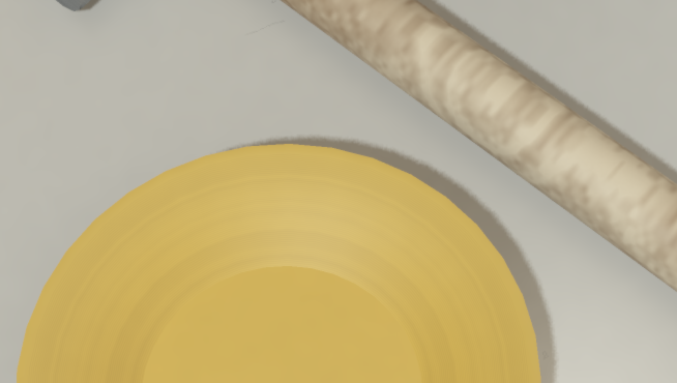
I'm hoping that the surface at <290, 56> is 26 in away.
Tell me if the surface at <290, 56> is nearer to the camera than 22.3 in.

yes

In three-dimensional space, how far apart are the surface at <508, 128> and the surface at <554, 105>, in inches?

0.6 in

